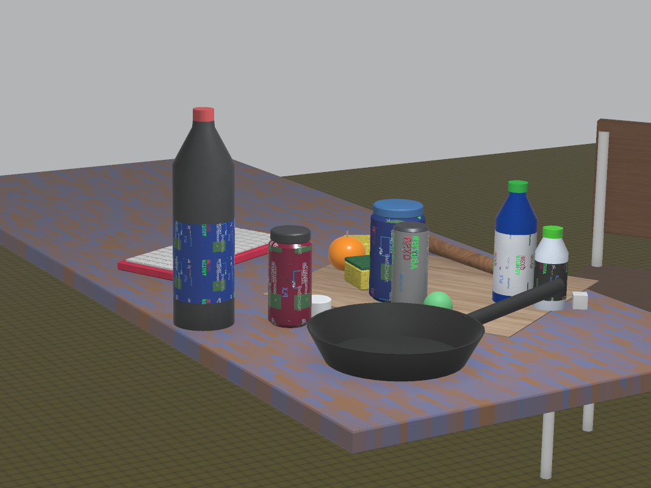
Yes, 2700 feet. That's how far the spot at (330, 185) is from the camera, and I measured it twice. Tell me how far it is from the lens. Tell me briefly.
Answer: About 24.9 feet, going by the photo. Is 2700 feet a typo?
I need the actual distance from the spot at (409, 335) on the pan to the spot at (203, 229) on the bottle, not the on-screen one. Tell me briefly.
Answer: That's roughly 1.1 feet.
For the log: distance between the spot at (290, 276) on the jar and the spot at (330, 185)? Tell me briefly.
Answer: Just about 17.1 feet.
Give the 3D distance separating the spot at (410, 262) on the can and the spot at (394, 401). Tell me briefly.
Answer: My estimate is 1.2 feet.
